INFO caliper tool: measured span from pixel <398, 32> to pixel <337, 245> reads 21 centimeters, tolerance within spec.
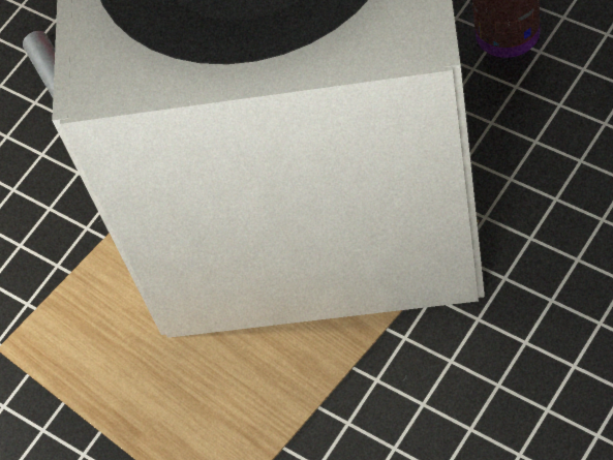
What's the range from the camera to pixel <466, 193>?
about 109 centimeters
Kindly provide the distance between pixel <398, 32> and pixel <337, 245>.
21 centimeters
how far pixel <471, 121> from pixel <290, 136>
about 34 centimeters
